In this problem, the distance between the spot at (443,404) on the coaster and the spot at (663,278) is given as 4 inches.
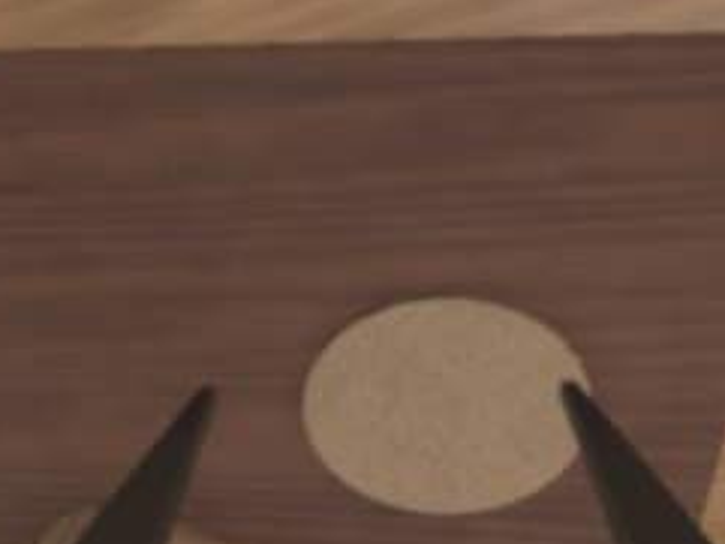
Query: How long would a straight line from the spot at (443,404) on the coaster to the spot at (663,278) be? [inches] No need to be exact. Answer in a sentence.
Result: Going straight from the spot at (443,404) on the coaster to the spot at (663,278) covers 4 inches.
